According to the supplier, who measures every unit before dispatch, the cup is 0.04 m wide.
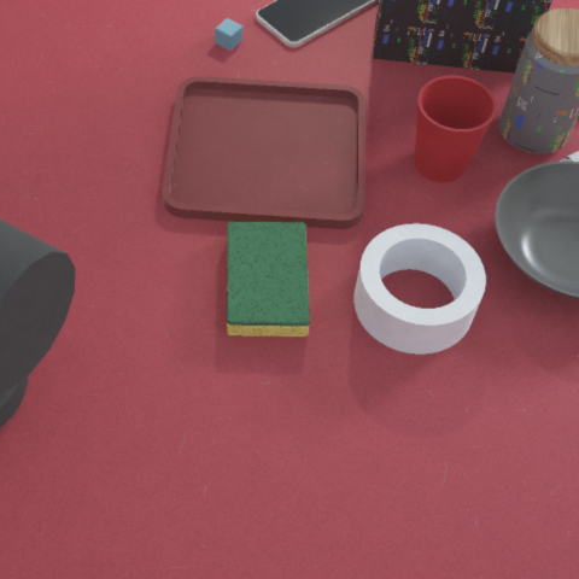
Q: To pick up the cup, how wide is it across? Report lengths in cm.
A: 4cm
